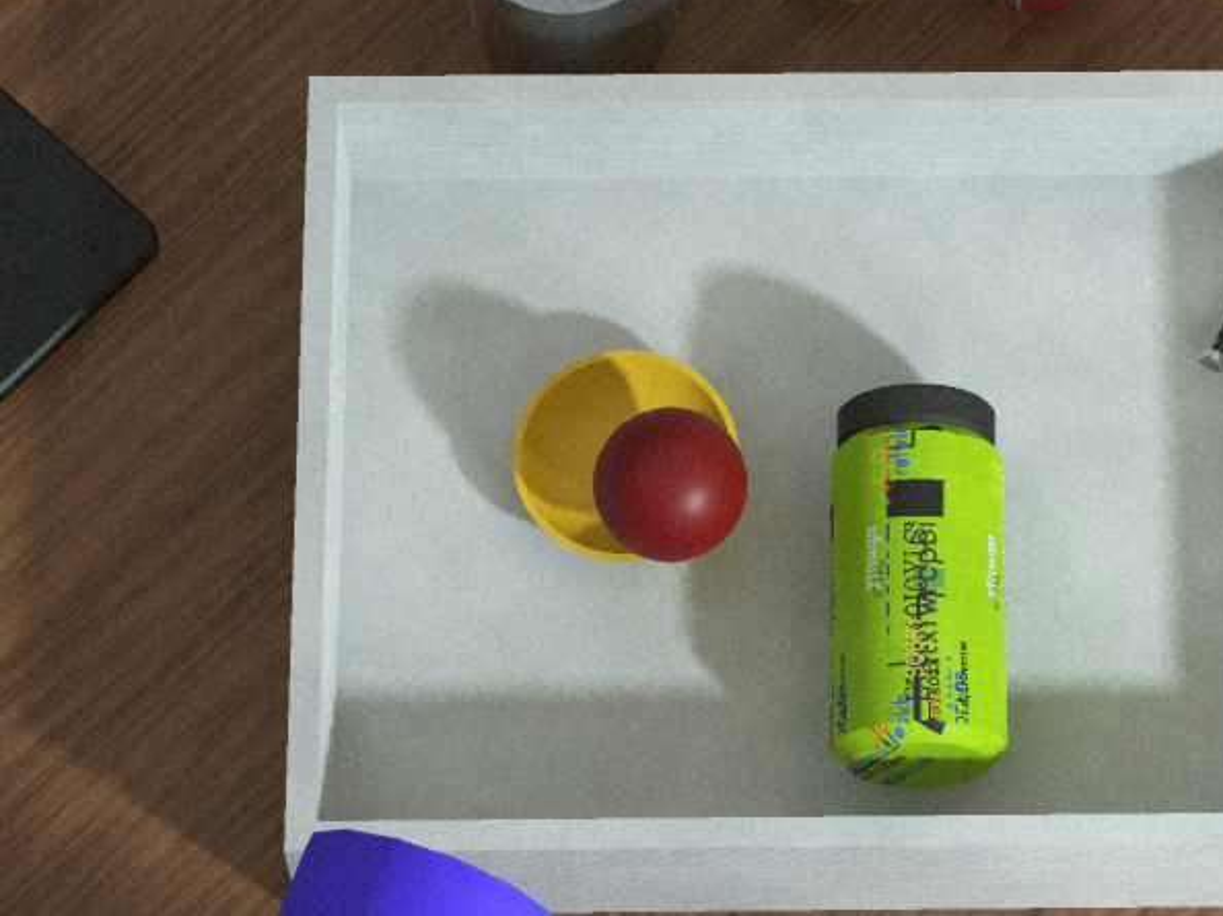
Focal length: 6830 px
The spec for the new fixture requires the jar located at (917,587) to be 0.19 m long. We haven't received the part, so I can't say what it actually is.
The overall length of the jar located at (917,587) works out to 0.15 m.
